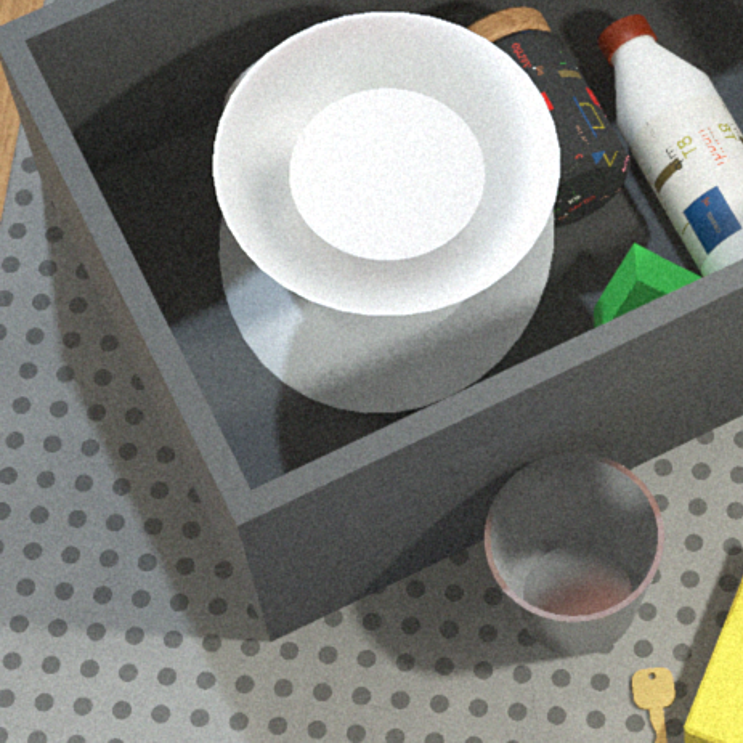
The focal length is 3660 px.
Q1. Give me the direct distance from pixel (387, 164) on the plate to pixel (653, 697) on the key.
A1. 30 cm

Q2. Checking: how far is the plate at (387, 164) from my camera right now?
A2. 187 cm

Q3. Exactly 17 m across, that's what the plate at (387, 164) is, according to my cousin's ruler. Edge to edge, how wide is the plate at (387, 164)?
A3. I think there's been a mix-up: it looks like 17 cm, not 17 m.

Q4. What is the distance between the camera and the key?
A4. 187 cm

